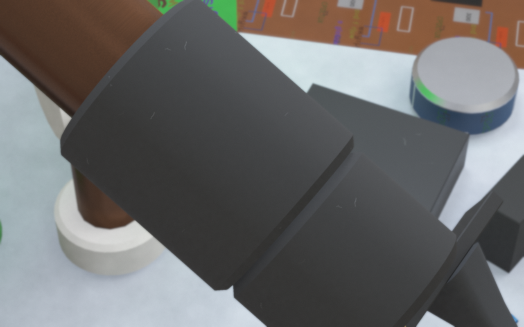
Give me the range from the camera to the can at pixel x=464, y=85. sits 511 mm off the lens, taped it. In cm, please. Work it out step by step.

Depth ~ 51.1 cm (as stated)
So the depth is 51.1 cm.
